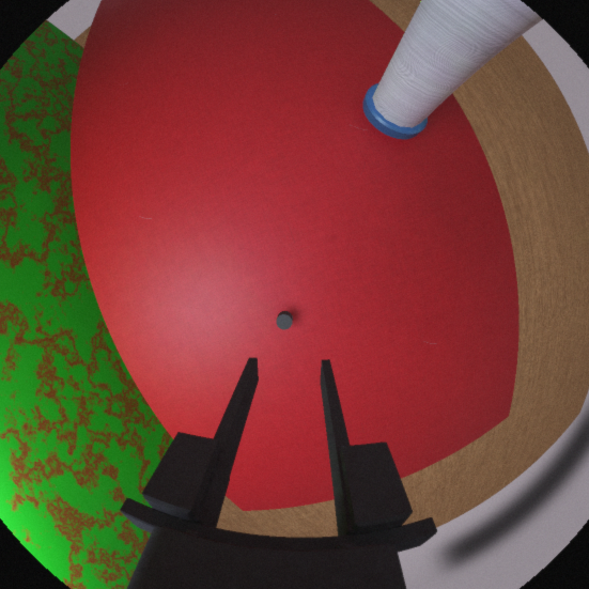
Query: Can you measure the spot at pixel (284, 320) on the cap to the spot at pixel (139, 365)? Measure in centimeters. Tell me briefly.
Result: Roughly 25.3 cm.
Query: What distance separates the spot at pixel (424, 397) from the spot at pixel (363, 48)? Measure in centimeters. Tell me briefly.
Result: About 56.5 cm apart.
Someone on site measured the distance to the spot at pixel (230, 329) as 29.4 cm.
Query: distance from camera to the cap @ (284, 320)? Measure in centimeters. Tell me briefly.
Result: 27.2 cm.
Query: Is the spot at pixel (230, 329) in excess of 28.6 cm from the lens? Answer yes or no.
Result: yes
